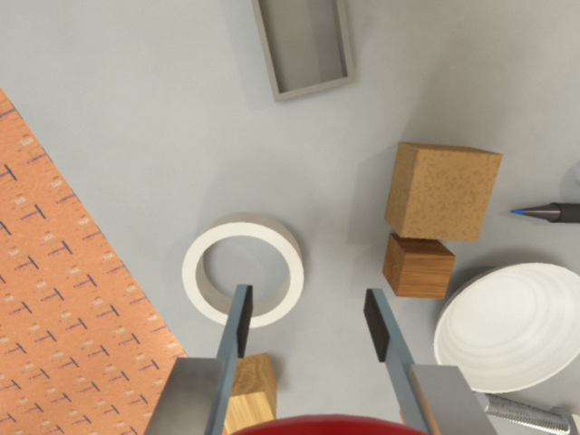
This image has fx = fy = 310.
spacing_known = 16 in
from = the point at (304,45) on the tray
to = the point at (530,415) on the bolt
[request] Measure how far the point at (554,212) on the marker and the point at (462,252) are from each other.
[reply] 2.9 in
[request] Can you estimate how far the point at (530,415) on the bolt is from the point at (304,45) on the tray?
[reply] 16 in
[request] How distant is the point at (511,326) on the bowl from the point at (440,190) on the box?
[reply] 7.3 in
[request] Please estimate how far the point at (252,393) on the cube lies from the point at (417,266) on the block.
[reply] 6.9 in
